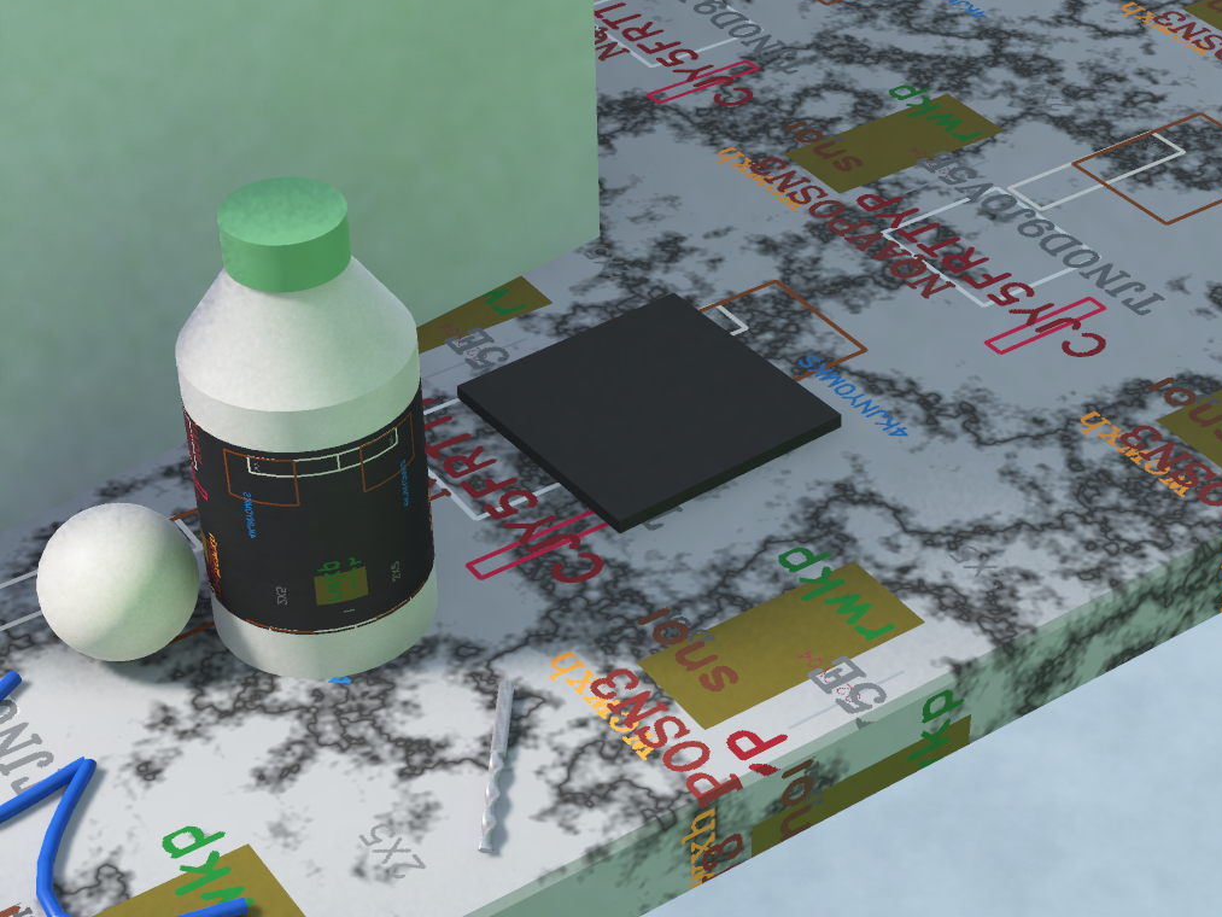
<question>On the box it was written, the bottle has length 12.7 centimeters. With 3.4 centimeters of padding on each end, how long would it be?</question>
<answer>19.5 centimeters</answer>
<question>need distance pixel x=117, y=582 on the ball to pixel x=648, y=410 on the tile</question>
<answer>roughly 16.8 centimeters</answer>
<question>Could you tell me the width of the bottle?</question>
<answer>roughly 5.6 centimeters</answer>
